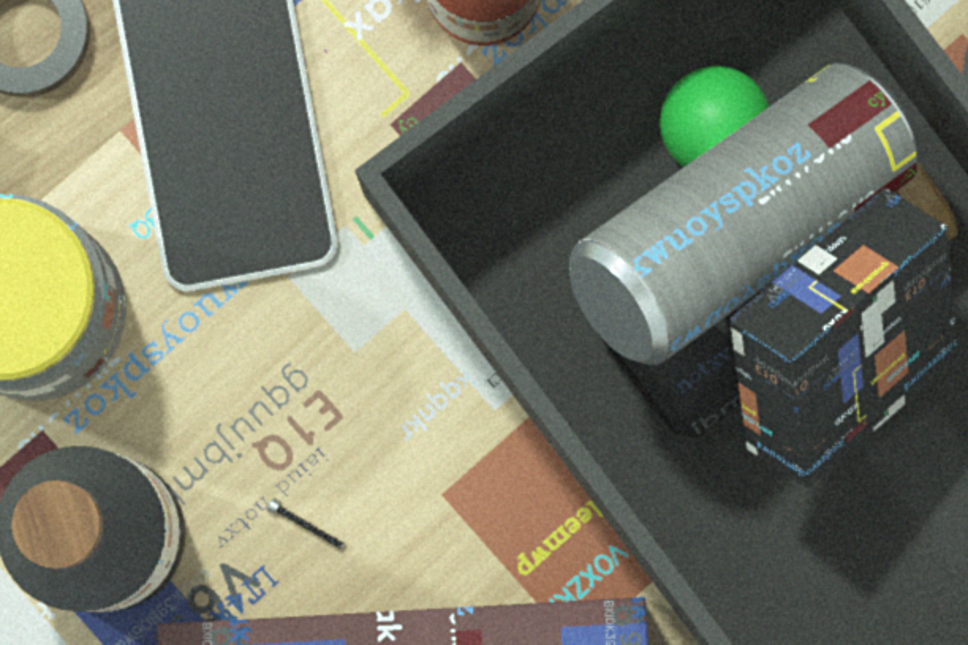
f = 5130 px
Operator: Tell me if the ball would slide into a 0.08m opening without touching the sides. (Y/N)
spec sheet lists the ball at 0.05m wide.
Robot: Y
